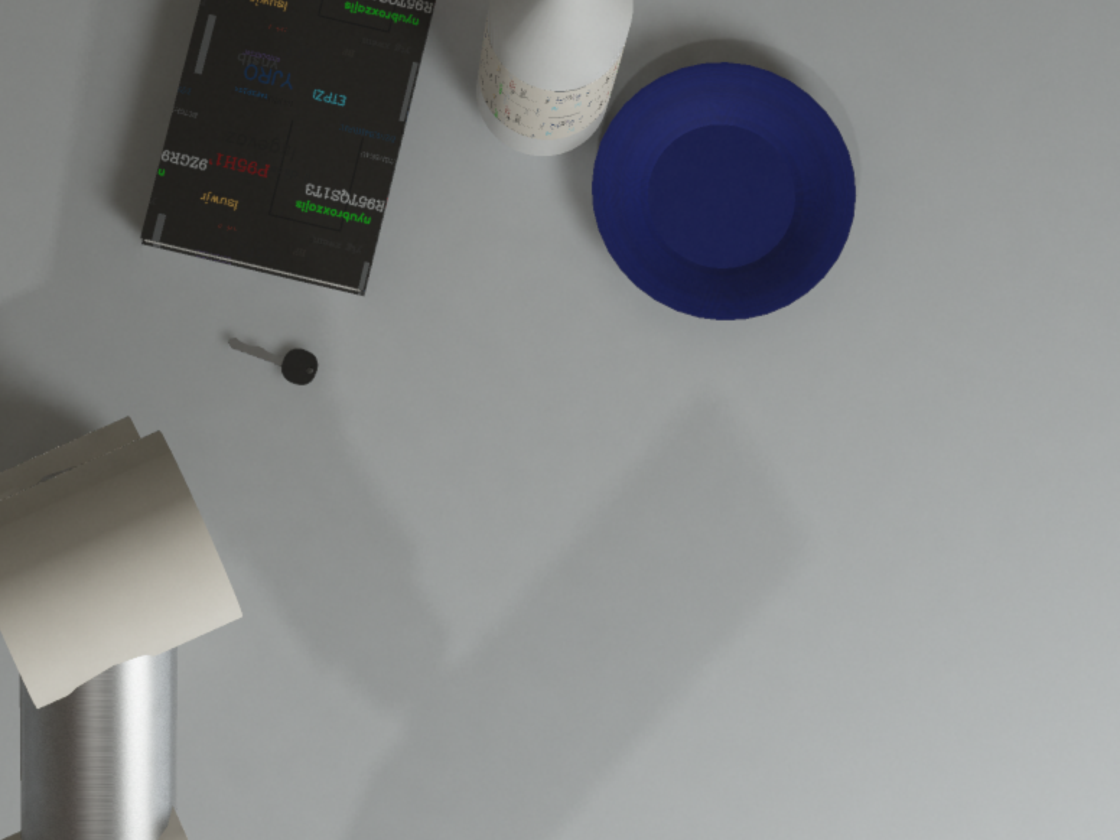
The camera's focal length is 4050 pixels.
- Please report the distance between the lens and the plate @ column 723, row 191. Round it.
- Maybe 2.3m.
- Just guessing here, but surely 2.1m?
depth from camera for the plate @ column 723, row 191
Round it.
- Depth: 2.3m.
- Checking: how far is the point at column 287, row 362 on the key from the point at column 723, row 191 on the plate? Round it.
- Close to 0.3m.
